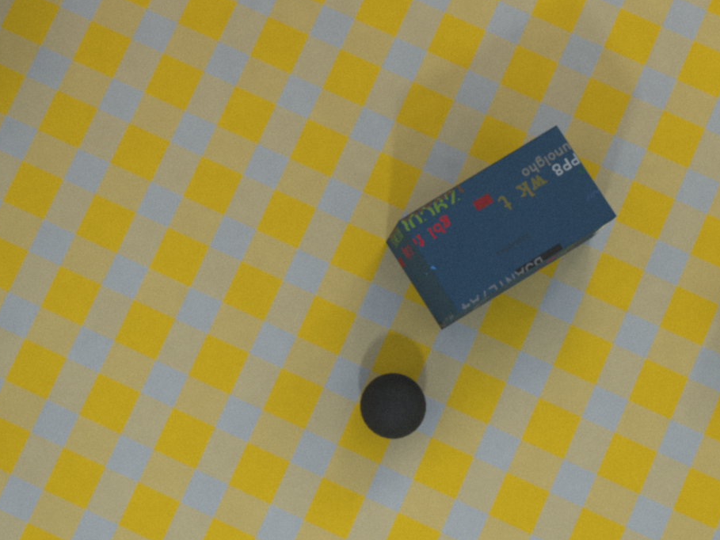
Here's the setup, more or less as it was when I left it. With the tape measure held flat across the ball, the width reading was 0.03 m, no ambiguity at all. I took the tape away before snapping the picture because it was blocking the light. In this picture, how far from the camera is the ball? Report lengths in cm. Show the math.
Actual size ≈ 3.0 cm (given)
Edges: (363, 420), (421, 391)
Size in the image = √((421 - 363)² + (420 - 391)²) = 65 px
Focal length ≈ 2000 px
Distance = focal length · actual size / size in the image = 2000 · 3.0 / 65 = 92.3 cm
